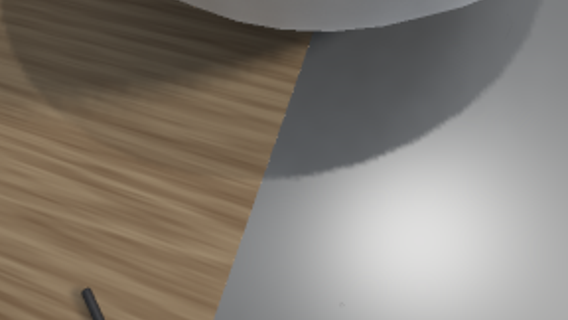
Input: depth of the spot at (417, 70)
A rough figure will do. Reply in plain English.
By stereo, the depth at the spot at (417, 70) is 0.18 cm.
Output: It looks closer to 0.18 m, so I'd double-check that 0.18 cm.
